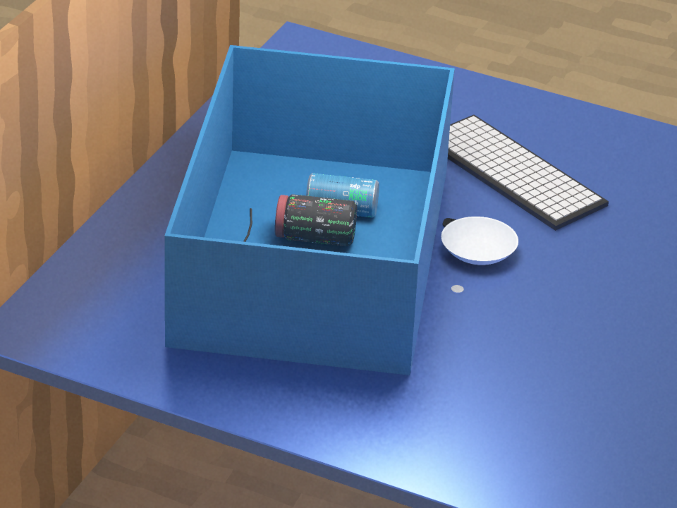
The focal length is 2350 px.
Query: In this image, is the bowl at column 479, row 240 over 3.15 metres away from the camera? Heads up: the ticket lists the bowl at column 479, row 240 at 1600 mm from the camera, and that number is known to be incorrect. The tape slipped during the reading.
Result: yep
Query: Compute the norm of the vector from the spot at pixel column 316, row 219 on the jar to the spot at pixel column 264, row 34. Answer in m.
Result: 2.19 metres
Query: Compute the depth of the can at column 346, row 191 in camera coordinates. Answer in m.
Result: 4.09 metres
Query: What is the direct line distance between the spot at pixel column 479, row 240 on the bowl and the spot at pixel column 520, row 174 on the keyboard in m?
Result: 0.21 metres
